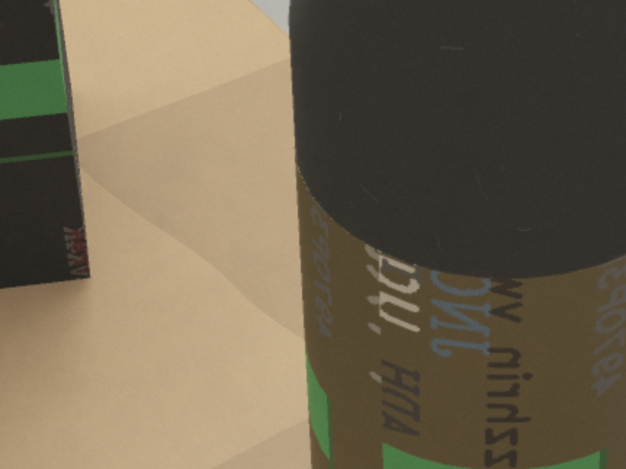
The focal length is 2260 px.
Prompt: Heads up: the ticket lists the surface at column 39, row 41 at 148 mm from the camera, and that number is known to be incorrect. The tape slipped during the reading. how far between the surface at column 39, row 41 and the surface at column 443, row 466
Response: It comes to 143 mm.

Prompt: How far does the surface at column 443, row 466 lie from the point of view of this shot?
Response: I'd estimate 331 mm.

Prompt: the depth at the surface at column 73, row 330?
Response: Somewhere near 465 mm.

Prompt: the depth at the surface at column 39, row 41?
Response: Approximately 433 mm.

